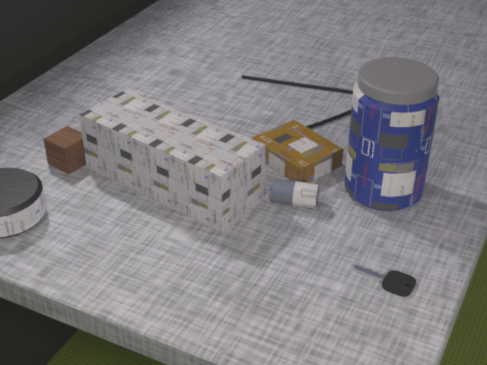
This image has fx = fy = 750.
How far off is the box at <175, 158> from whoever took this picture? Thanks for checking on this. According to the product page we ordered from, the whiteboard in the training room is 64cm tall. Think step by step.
Real size ~ 9.9 cm
Edge pixels: (155, 199), (188, 114)
Size in pixels = sqrt((188 - 155)**2 + (199 - 114)**2) = 91 px
Distance from the camera = focal length * real size / size in pixels = 750 * 9.9 / 91 = 81.6 cm
